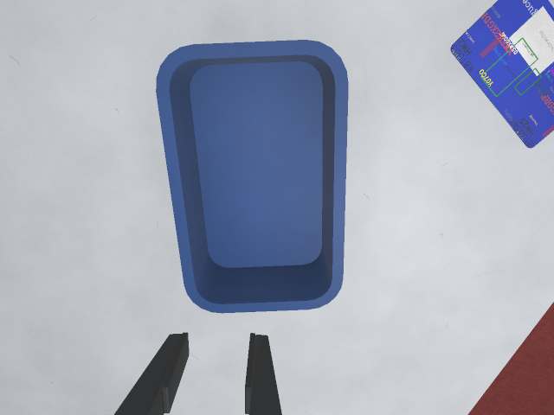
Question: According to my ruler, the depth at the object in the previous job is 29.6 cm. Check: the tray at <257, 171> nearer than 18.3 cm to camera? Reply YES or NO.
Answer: NO

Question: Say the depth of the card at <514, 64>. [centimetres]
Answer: 20.6

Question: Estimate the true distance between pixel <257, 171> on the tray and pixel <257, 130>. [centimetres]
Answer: 2.6

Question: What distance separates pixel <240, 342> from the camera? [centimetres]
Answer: 27

